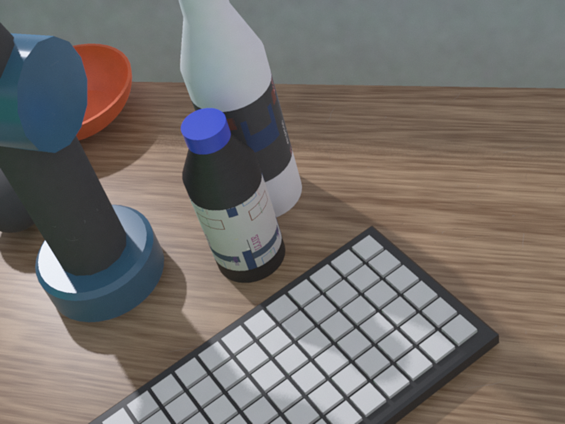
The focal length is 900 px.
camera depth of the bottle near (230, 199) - 59.9 cm
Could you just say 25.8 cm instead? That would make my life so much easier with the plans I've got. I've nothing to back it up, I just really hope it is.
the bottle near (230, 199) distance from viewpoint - 59.9 cm
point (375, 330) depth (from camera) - 59.4 cm
